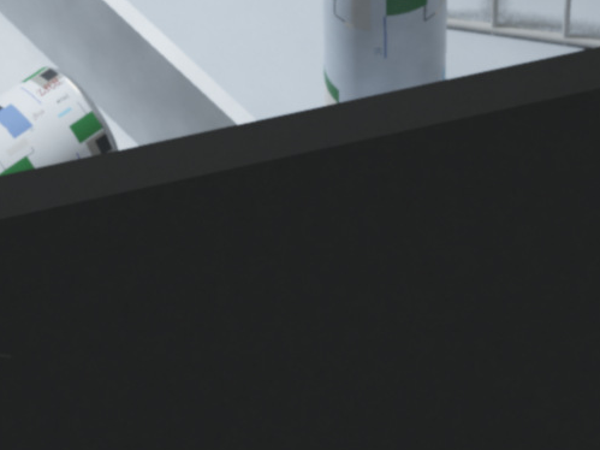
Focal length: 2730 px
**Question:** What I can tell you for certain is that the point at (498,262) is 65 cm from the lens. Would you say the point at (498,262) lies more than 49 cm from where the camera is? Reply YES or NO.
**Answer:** YES

